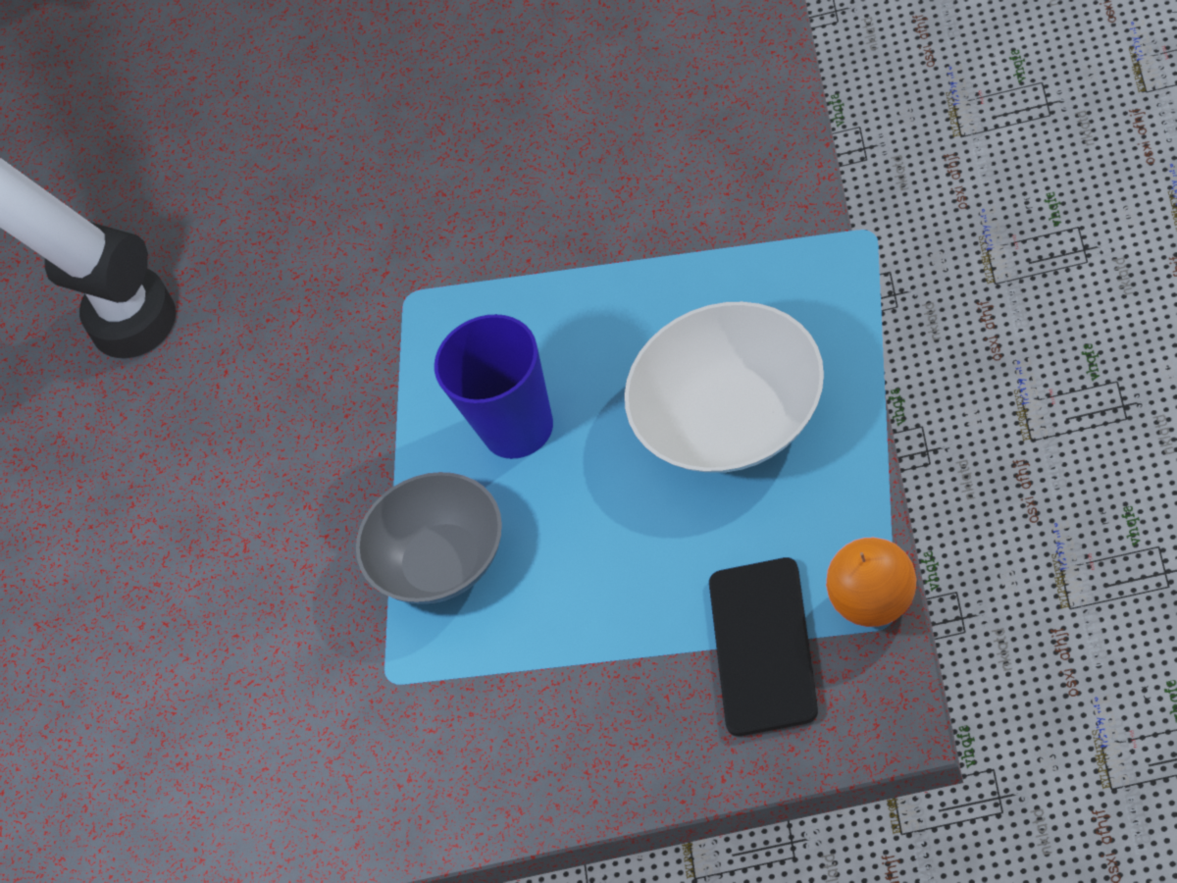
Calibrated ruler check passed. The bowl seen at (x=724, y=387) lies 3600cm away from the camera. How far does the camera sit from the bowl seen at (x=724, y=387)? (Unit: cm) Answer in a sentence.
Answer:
Roughly 264cm. The 3600cm figure must have the wrong number or unit.
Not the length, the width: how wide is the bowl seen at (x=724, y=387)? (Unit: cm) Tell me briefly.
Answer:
15cm or so.
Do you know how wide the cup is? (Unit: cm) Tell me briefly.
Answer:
roughly 7cm
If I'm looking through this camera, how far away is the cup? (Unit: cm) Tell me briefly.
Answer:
Depth: 267cm.
